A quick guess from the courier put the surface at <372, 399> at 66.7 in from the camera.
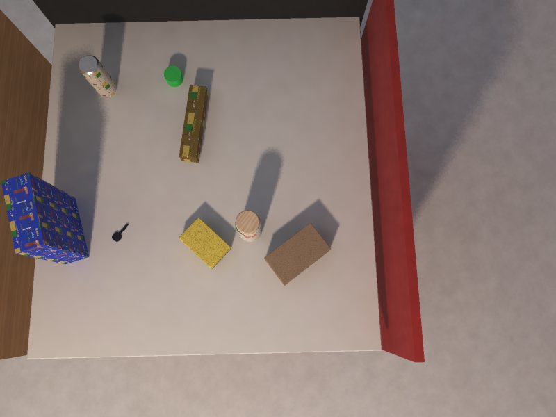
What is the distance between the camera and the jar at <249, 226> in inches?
42.6 in
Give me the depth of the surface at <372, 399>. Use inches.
76.9 in
